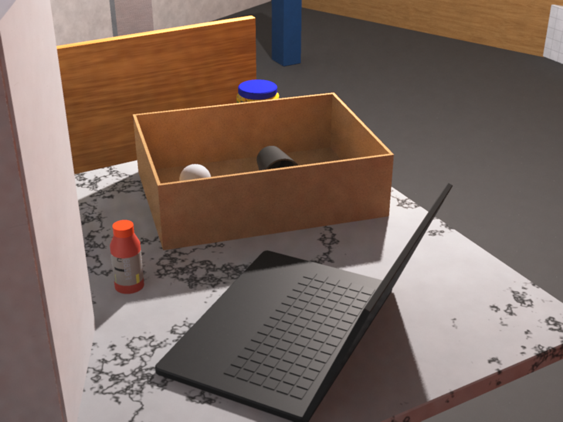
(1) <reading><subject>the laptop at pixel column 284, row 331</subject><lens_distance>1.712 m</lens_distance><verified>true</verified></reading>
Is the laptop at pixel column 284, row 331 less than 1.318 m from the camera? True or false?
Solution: False.
